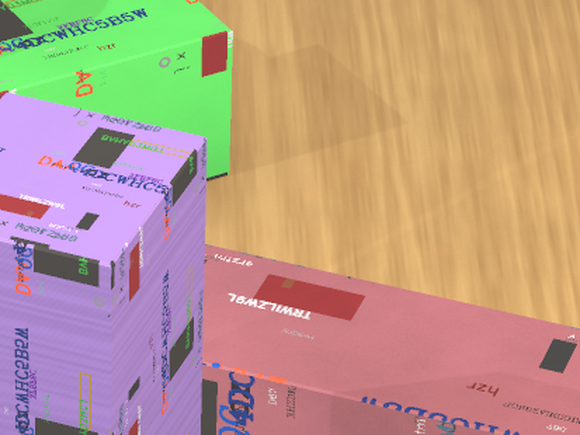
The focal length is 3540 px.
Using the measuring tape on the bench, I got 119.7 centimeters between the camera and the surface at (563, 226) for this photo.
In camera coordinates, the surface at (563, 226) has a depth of 119.7 centimeters.
